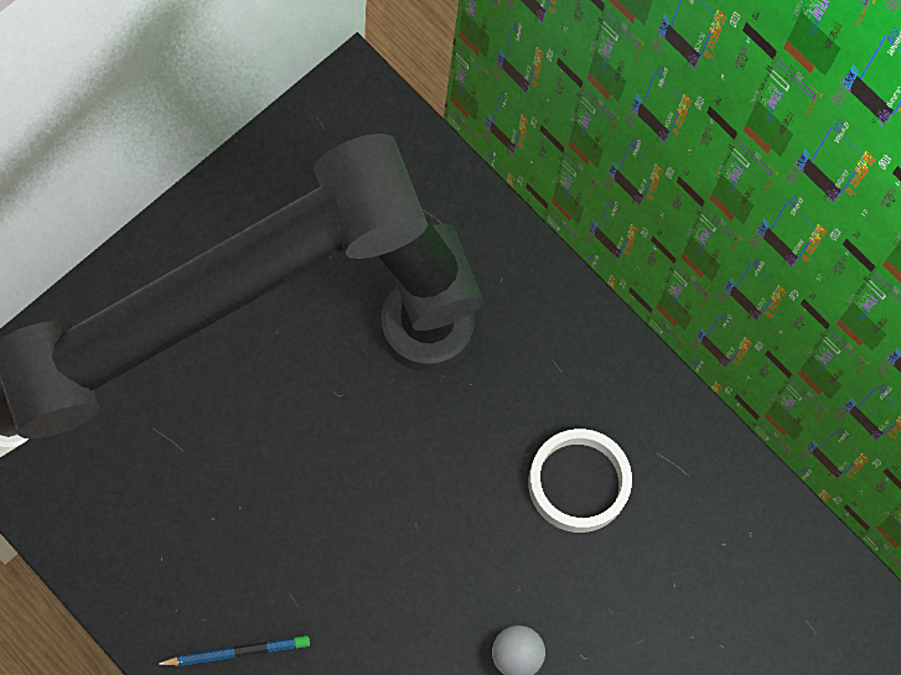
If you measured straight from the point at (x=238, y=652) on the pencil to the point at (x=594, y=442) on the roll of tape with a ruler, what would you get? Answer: 38 centimetres
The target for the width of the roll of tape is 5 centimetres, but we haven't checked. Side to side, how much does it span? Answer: 9 centimetres
